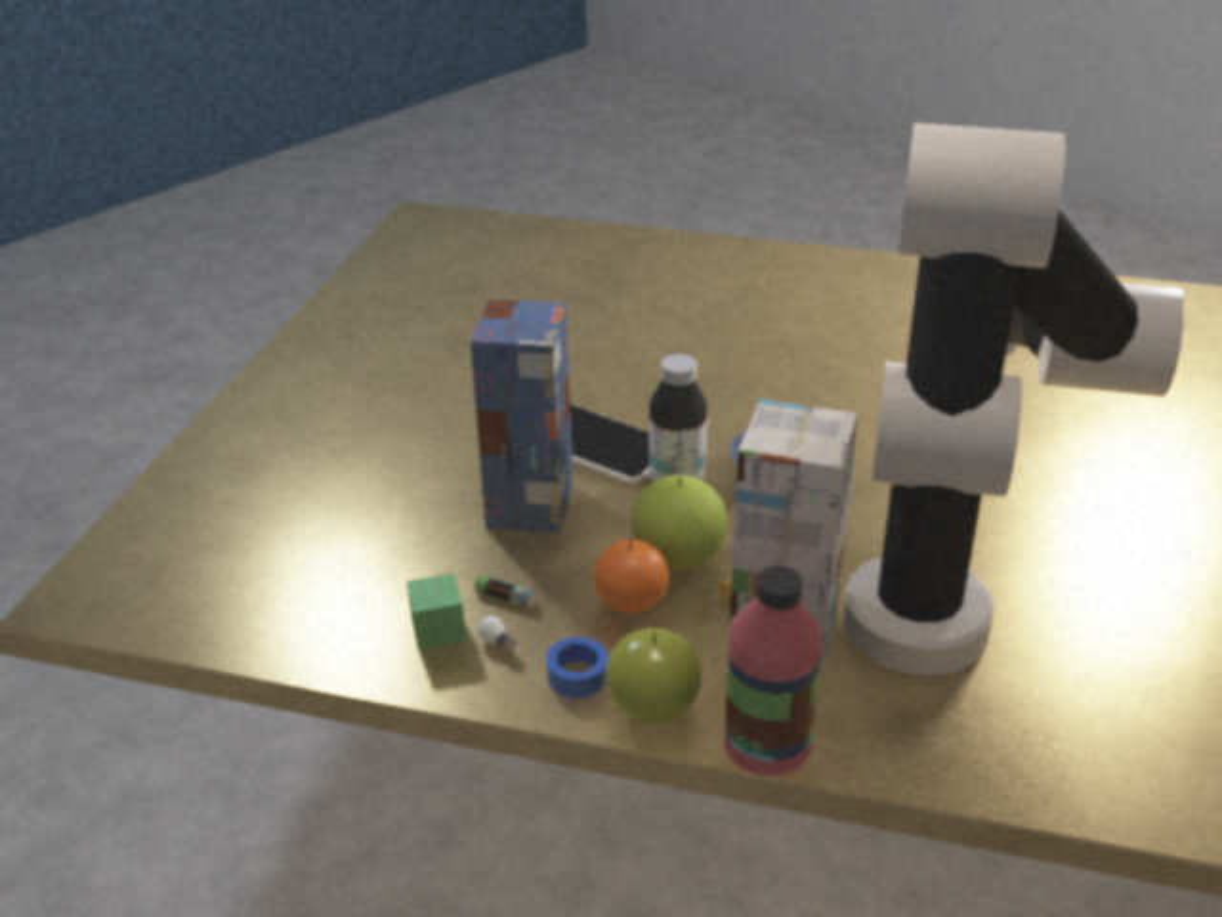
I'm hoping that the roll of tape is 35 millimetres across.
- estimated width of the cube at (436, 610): 39 millimetres.
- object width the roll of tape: 45 millimetres.
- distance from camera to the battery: 1116 millimetres.
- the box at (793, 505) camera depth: 963 millimetres.
